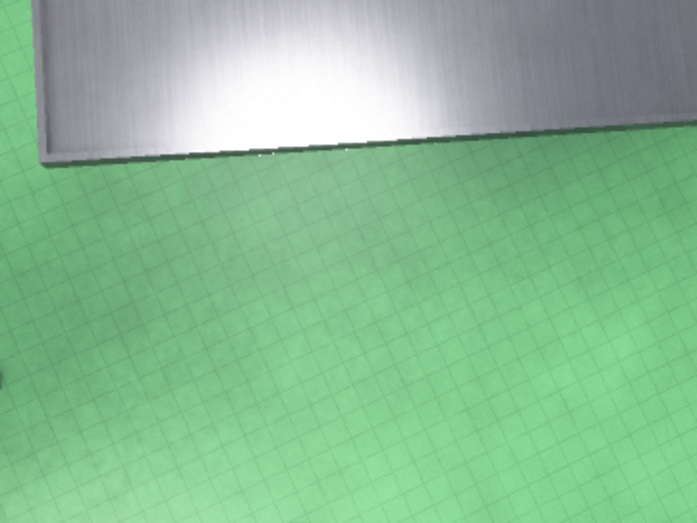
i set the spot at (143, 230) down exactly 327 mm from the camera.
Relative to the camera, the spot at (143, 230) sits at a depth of 327 mm.
